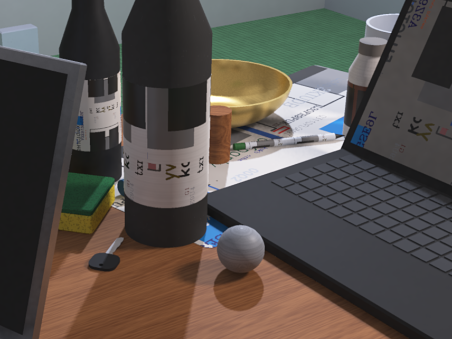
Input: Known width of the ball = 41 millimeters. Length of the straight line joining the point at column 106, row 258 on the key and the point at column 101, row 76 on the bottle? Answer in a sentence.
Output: I get 200 millimeters.
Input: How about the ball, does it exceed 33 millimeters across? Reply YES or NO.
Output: YES
